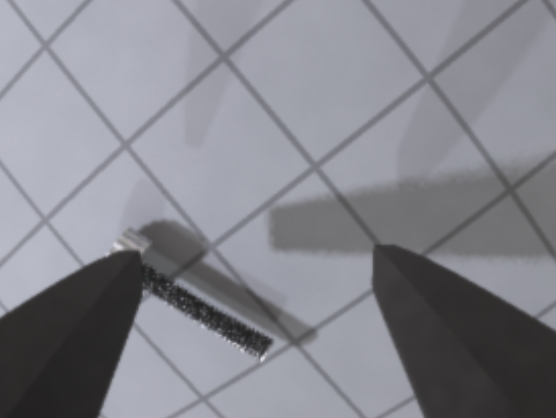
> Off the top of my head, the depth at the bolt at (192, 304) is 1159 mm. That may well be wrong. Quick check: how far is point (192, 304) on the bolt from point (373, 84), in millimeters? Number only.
96
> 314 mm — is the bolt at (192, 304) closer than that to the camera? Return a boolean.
true
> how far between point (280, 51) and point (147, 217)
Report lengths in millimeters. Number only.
76
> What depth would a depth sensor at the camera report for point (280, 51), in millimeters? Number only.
186
